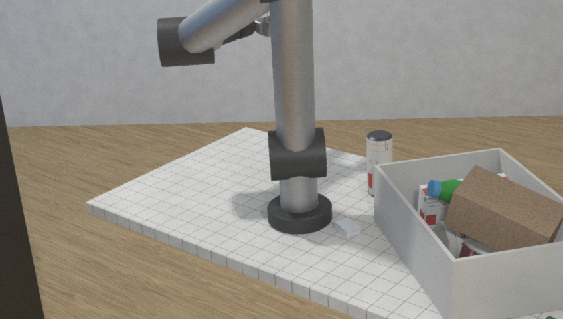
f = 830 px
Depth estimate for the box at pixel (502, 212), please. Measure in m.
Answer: 1.32 m, roughly.
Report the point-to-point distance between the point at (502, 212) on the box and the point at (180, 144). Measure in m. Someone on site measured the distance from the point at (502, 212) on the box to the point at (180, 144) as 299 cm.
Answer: Straight line: 2.99 m.
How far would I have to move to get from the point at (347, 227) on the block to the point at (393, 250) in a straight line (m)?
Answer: I get 0.11 m.
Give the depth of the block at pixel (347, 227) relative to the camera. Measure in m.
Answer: The camera is 1.59 m from the block at pixel (347, 227).
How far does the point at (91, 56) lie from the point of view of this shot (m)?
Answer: The camera is 4.35 m from the point at (91, 56).
